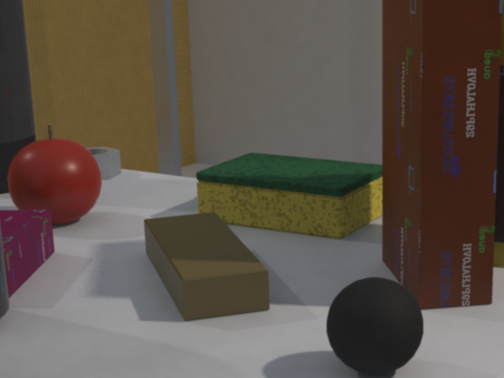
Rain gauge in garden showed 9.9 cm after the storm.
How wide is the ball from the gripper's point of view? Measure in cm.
4.1
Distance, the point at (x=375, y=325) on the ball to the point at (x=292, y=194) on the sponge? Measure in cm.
24.1
